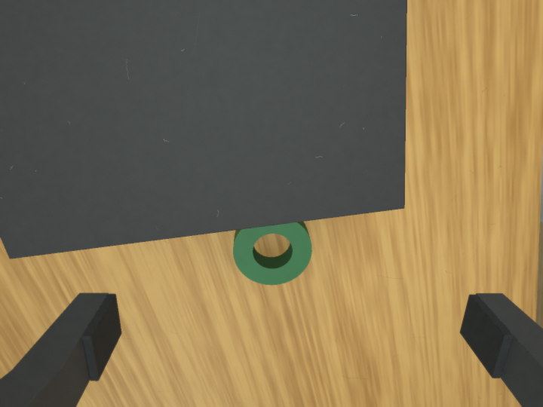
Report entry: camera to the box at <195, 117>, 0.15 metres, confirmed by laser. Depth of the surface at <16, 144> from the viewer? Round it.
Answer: The camera is 0.15 metres from the surface at <16, 144>.
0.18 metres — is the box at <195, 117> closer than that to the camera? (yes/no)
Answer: Yes.
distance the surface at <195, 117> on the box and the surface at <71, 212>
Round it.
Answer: Straight line: 0.07 metres.
